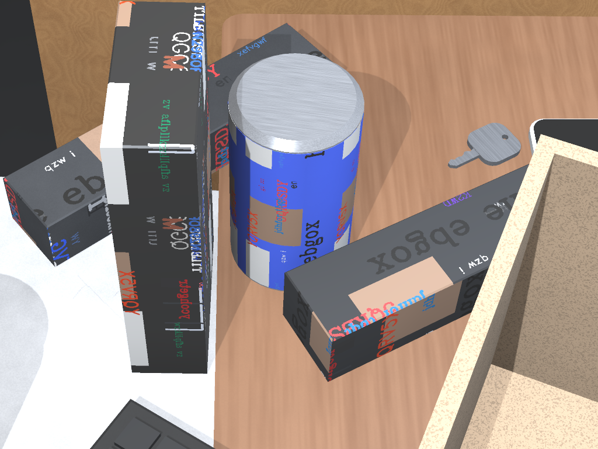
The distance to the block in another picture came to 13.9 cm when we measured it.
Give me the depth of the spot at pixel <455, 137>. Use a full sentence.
The camera sees the spot at pixel <455, 137> at a depth of 74 cm.
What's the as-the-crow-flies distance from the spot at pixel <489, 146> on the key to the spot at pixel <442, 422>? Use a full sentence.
From the spot at pixel <489, 146> on the key to the spot at pixel <442, 422> it is 33.2 cm.
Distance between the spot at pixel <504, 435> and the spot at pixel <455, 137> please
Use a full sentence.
From the spot at pixel <504, 435> to the spot at pixel <455, 137> it is 20.4 cm.
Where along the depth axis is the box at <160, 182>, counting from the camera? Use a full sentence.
The distance between the lens and the box at <160, 182> is 51 cm.
